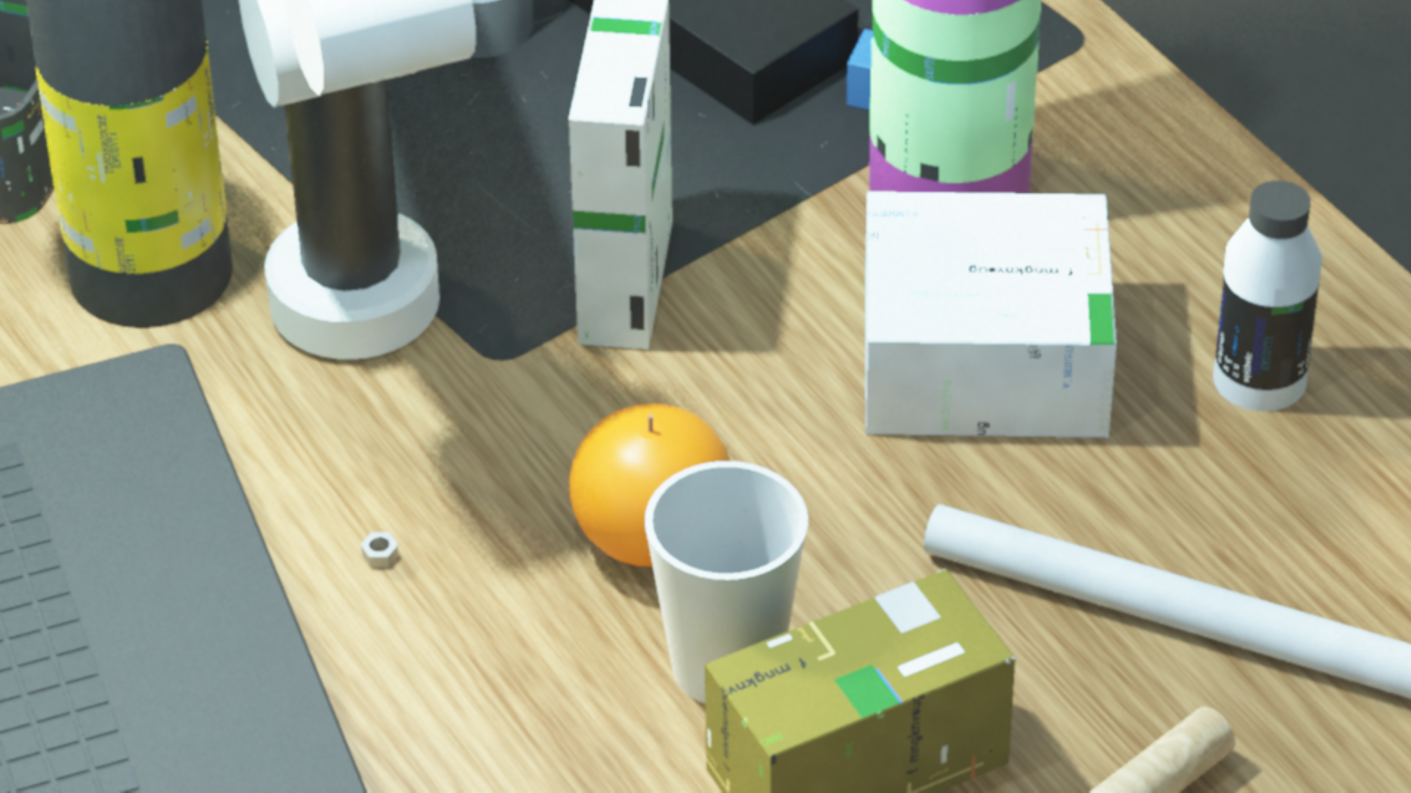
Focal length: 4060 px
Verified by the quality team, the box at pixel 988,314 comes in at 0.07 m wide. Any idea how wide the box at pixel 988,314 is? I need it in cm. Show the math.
Physical size = 7.0 cm (your figure)
No estimate is needed, so the answer is 7.0 cm.
